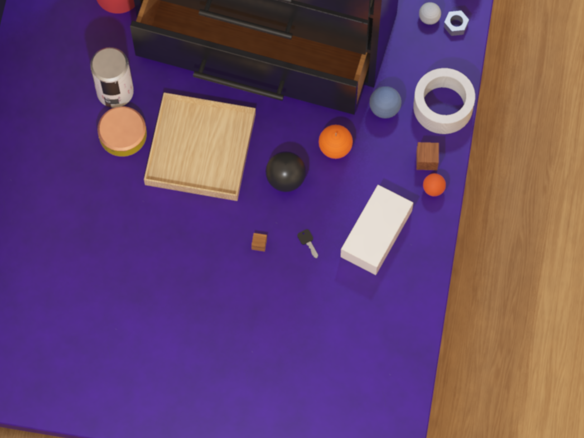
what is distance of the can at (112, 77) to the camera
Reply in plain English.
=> In camera coordinates, the can at (112, 77) has a depth of 3.4 m.
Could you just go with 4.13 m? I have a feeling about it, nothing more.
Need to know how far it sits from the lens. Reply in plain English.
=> The scene depth at the can at (112, 77) is 3.4 m.
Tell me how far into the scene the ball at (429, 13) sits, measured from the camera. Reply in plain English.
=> The ball at (429, 13) is at a depth of 3.54 m.
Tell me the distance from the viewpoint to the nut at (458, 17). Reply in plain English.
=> The camera is separated from the nut at (458, 17) by 3.56 m.
